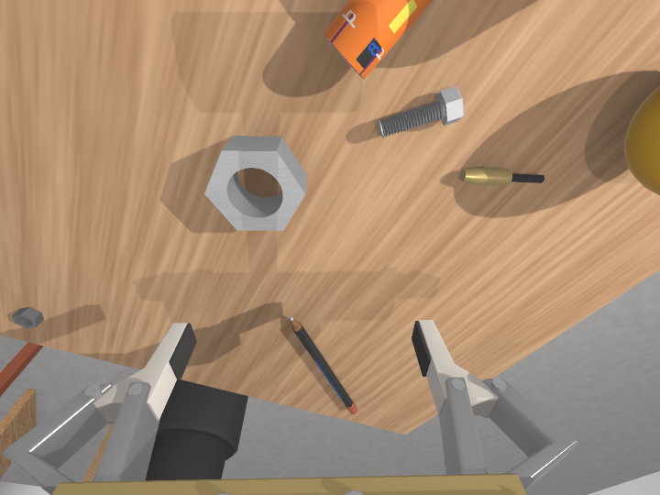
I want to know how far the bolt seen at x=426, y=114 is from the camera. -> 0.128m
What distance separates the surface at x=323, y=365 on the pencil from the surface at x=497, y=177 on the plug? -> 0.175m
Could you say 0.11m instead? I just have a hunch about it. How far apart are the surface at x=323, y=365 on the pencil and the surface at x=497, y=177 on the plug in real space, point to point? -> 0.175m
